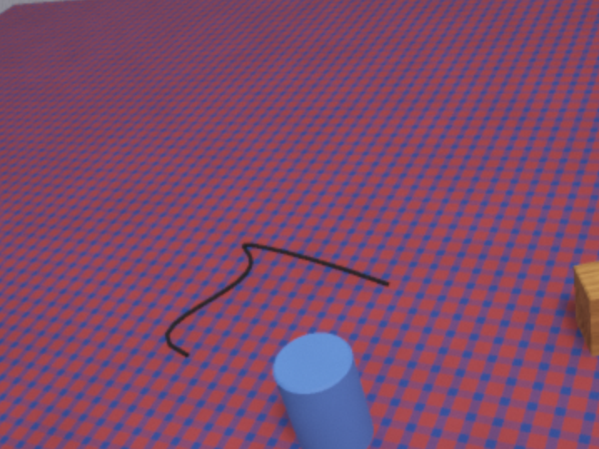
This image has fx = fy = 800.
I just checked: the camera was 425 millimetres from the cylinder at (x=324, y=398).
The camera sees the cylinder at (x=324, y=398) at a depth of 425 millimetres.
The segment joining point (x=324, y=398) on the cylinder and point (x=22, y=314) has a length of 337 millimetres.
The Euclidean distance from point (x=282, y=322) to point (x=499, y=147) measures 255 millimetres.
